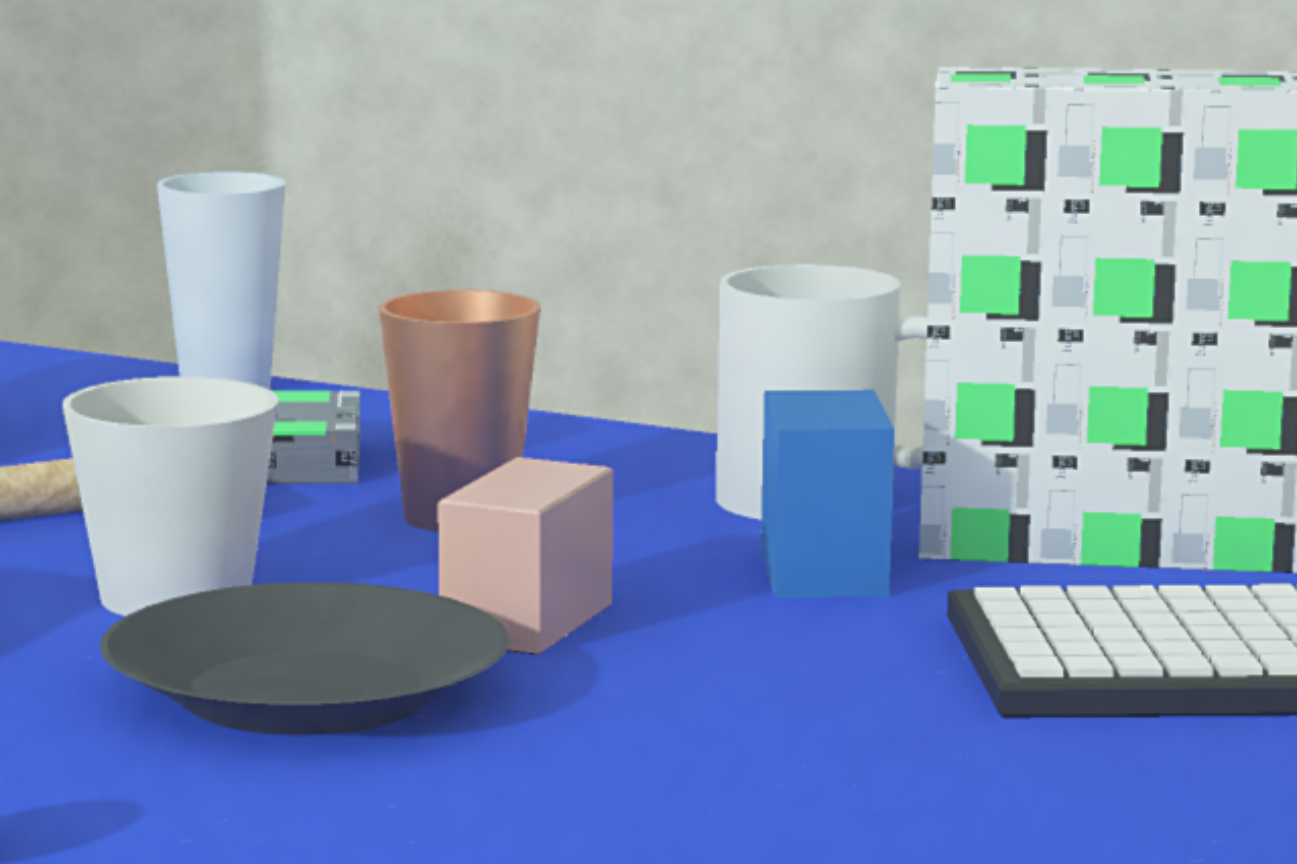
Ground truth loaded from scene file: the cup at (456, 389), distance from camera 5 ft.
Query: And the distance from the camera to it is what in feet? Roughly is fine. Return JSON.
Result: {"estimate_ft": 5}
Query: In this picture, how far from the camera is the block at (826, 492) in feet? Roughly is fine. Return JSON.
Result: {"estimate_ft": 5}
